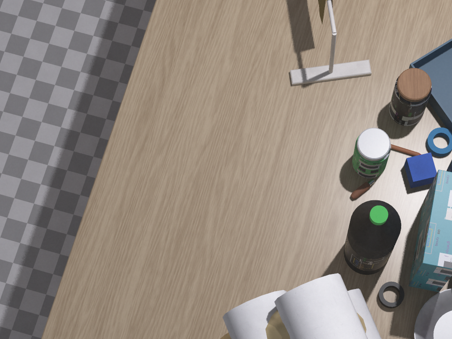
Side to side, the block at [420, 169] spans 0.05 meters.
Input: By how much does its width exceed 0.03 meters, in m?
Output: 0.02 meters
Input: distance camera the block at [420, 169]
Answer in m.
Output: 1.88 meters
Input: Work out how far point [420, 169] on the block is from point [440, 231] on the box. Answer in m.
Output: 0.22 meters
